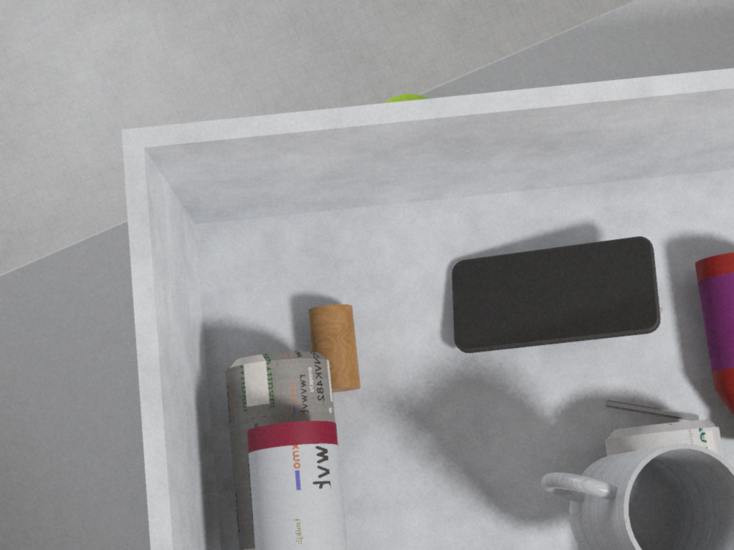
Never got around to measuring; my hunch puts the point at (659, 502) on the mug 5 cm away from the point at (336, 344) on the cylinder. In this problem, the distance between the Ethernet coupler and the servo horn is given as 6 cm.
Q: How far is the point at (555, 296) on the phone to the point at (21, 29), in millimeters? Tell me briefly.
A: About 1155 millimeters.
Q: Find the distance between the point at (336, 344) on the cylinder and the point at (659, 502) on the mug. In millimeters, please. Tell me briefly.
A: Roughly 259 millimeters in a straight line.
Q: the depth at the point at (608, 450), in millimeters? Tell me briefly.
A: The camera is 878 millimeters from the point at (608, 450).
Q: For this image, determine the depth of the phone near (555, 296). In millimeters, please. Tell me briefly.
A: 905 millimeters.
